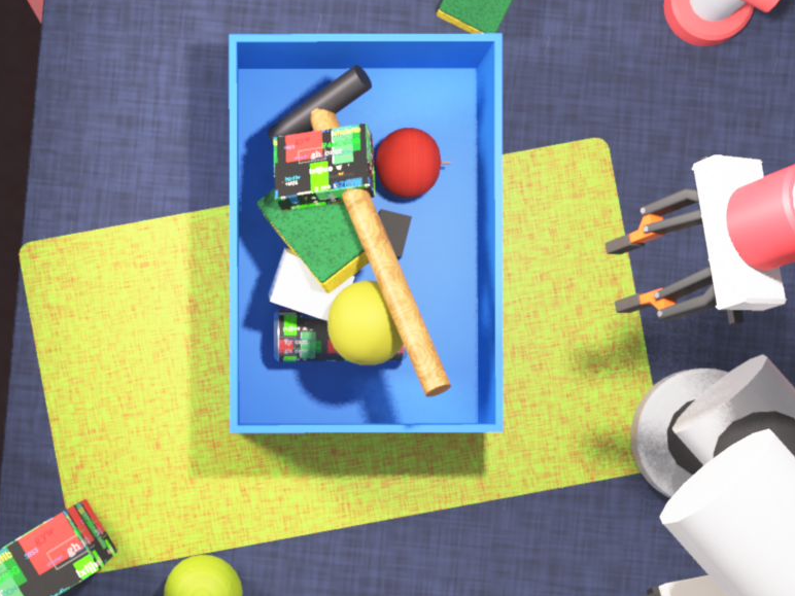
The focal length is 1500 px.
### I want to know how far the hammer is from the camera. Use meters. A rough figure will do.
1.4 m

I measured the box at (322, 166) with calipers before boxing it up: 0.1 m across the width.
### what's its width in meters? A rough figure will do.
0.1 m

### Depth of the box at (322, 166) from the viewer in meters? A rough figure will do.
1.5 m

